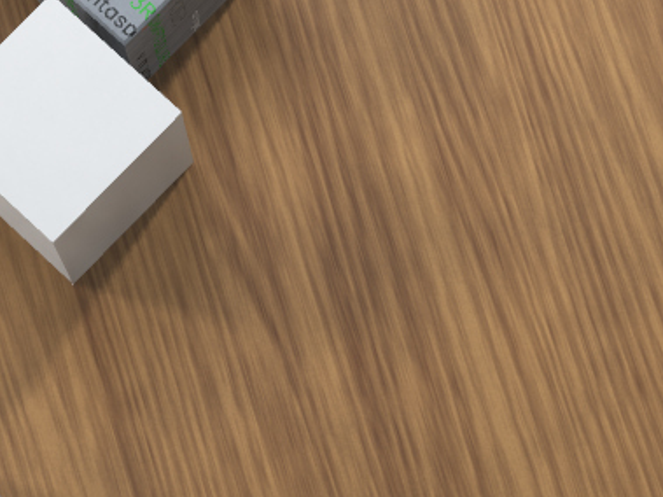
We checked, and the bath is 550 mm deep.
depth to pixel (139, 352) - 639 mm
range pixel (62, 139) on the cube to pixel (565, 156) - 130 mm
